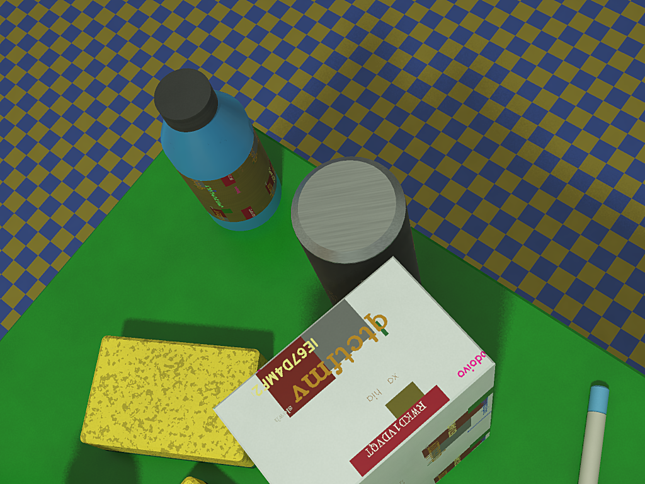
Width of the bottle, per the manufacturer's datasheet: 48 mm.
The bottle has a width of 48 mm.
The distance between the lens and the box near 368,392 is 323 mm.
